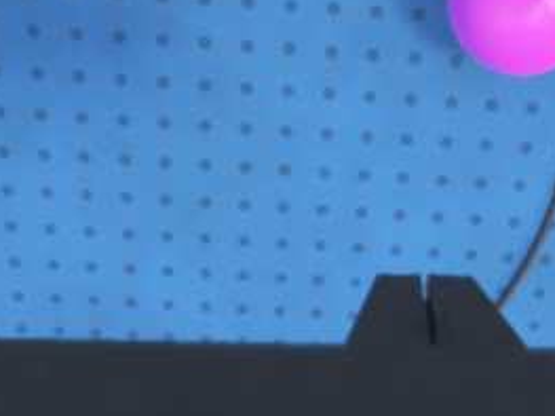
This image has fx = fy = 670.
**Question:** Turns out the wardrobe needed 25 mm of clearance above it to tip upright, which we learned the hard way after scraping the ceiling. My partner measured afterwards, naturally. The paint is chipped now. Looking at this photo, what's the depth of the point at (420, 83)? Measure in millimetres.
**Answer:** Depth: 298 mm.

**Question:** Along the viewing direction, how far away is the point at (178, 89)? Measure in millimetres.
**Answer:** 311 mm or so.

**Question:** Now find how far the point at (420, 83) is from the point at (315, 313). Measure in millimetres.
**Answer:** Estimated: 126 mm.

